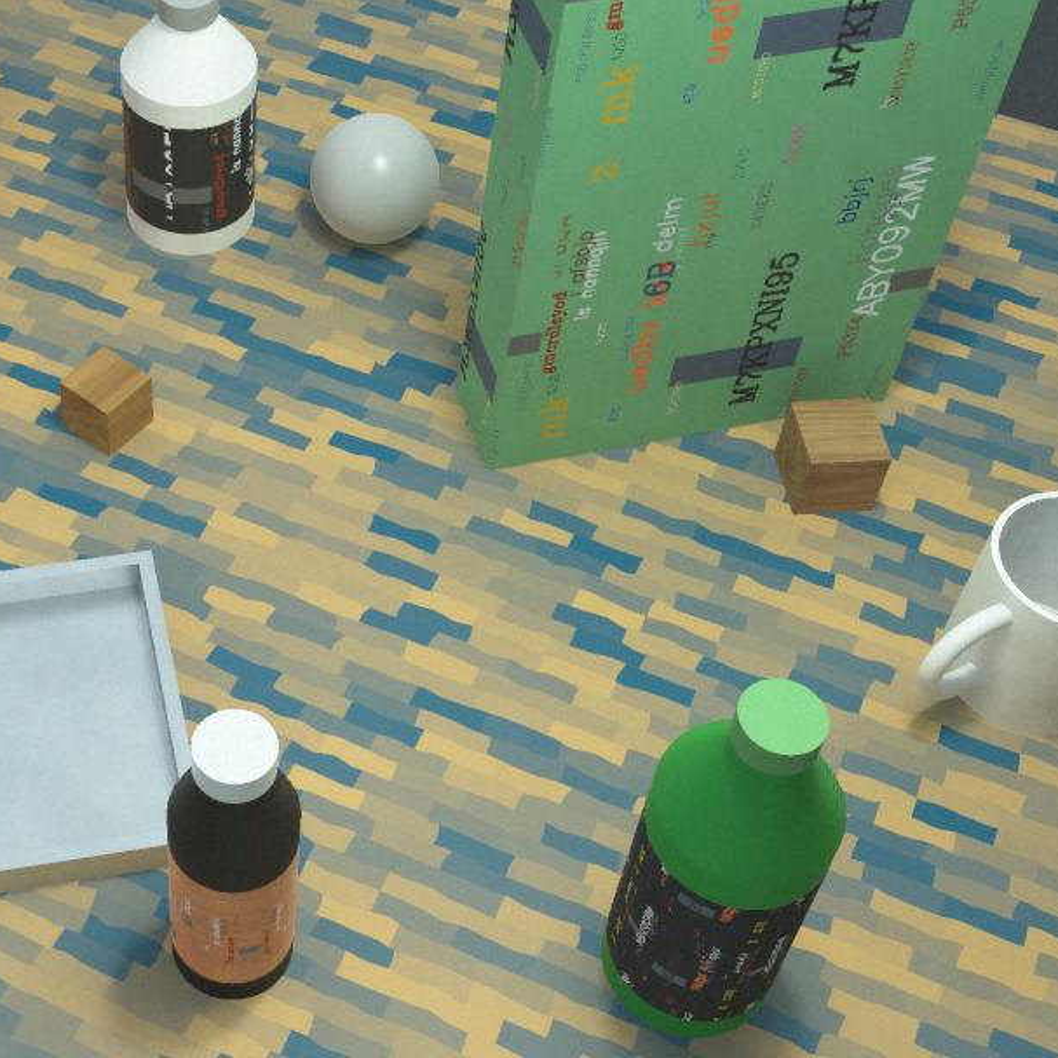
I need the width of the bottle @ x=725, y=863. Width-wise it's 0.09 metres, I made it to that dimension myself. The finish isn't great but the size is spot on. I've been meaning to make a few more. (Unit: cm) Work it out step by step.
Physical span = 9.0 cm, as given
So the width is 9.0 cm.
